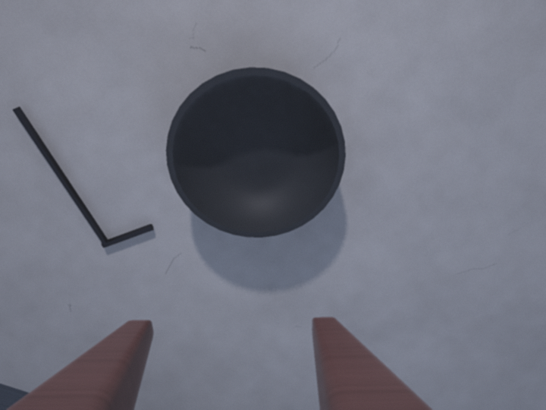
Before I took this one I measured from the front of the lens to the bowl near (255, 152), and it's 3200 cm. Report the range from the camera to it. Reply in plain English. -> That 3200 cm doesn't fit this picture. I'd estimate 21 cm.
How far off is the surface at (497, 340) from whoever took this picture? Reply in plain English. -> Roughly 27.7 cm from the viewpoint.
